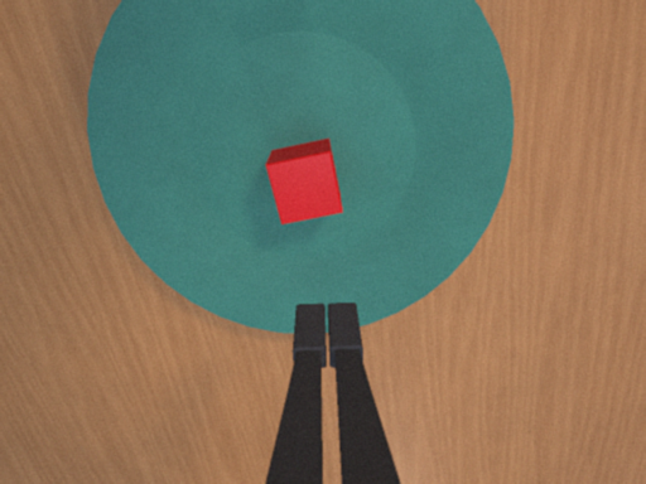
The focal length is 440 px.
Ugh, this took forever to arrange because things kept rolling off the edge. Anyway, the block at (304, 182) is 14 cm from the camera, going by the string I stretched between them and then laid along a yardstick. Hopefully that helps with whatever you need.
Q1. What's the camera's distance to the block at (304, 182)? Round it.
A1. 14 cm.

